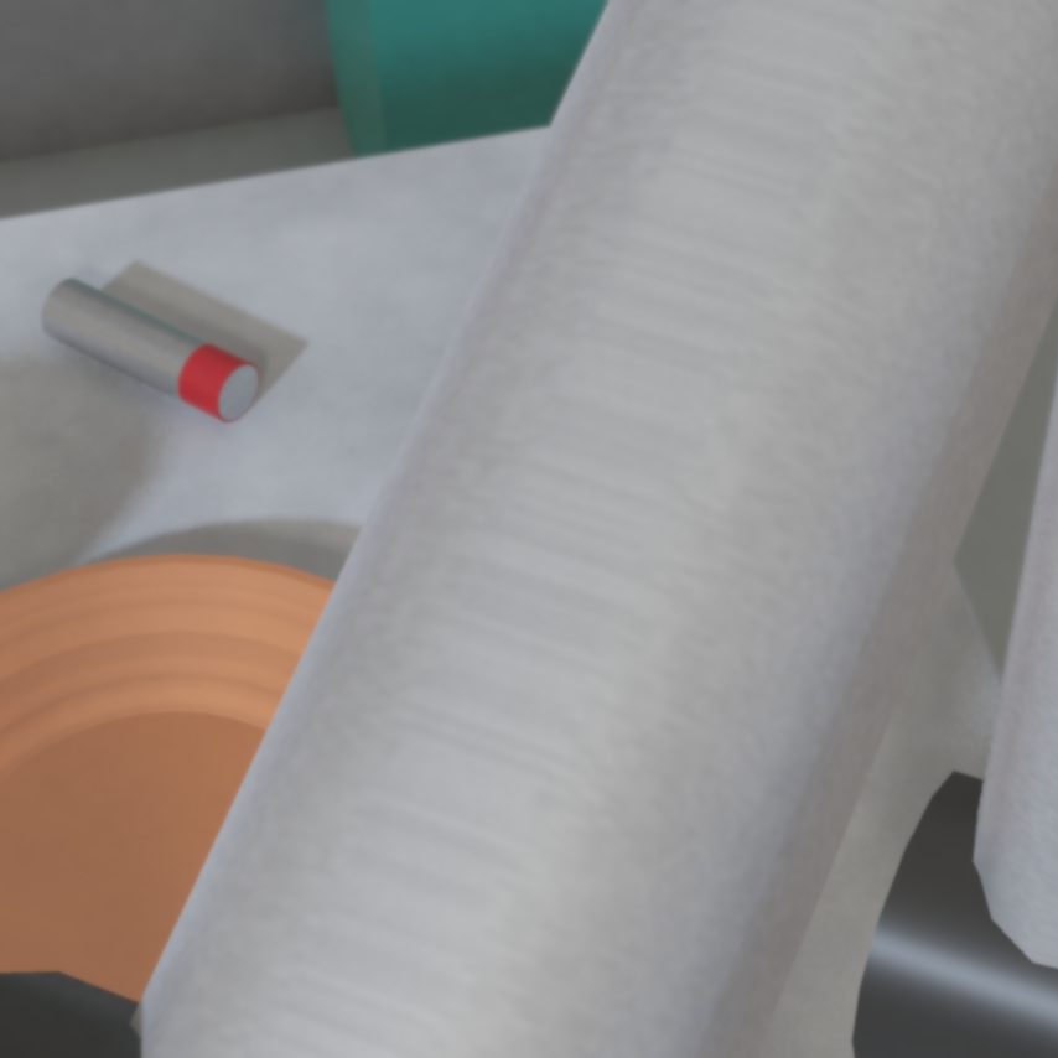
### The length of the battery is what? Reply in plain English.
That's around 6.8cm.

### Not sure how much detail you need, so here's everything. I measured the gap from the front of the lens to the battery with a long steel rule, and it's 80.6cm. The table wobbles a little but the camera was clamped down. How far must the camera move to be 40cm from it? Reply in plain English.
It works out to 40.6cm.

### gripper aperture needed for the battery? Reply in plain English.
1.8cm

